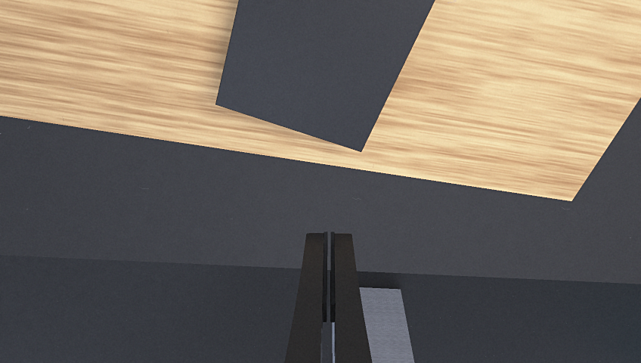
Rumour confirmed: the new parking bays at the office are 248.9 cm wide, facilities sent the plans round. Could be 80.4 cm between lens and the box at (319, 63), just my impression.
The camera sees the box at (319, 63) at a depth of 31.4 cm.
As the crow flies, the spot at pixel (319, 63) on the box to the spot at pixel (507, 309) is 189.4 cm.
